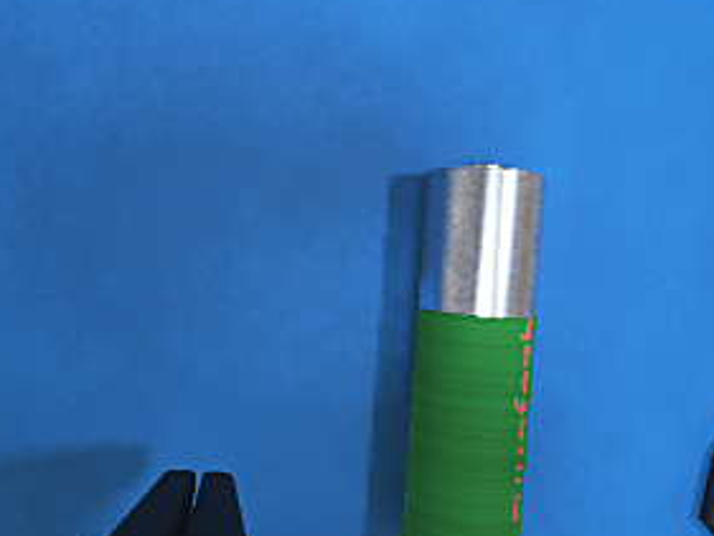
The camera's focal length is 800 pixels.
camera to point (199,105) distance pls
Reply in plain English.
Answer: Estimated at 14.4 cm.
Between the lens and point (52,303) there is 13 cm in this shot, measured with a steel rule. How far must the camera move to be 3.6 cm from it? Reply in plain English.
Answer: That comes to 9.4 cm.
